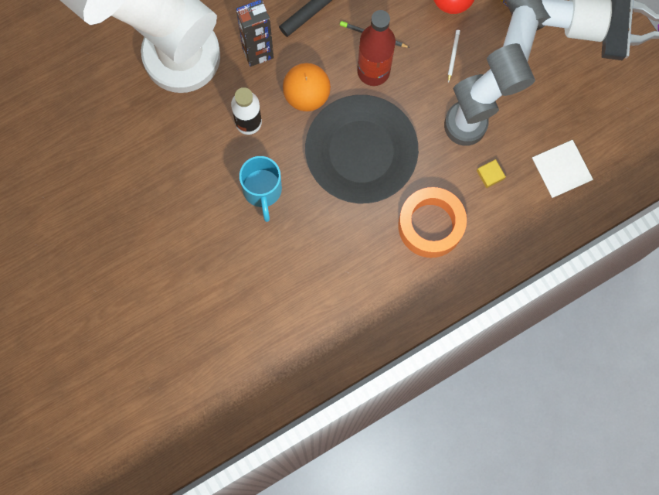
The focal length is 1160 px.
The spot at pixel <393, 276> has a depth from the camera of 2 m.
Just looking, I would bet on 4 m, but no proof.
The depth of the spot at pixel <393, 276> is 2 m.
